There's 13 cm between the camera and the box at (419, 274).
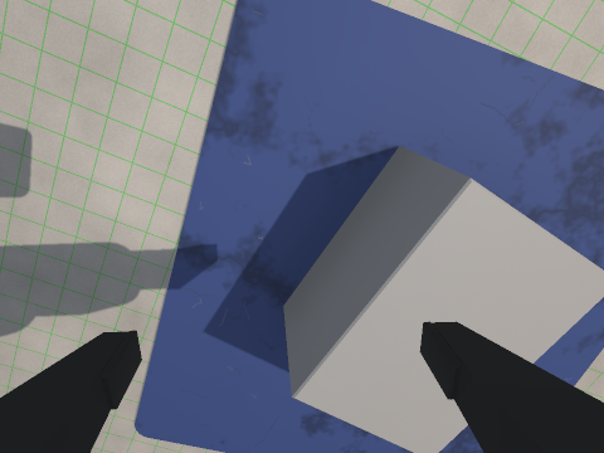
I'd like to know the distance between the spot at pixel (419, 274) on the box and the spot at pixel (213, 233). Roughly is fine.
10 cm.
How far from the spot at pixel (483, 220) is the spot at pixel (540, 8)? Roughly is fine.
11 cm.
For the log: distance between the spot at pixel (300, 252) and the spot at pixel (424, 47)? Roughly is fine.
11 cm.
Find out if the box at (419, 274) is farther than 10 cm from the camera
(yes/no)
Yes.
